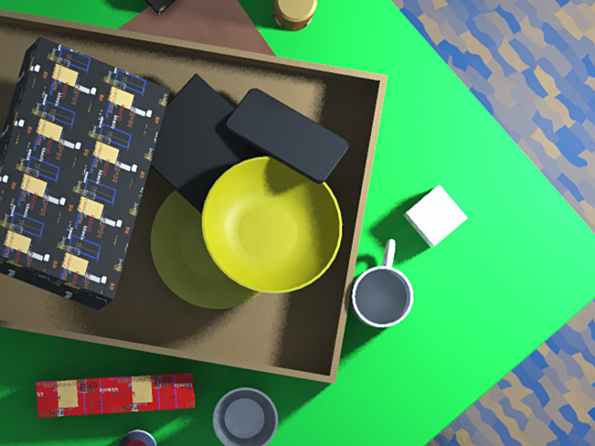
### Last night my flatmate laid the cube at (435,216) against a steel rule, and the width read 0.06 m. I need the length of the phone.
0.15 m

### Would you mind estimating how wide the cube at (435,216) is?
0.06 m

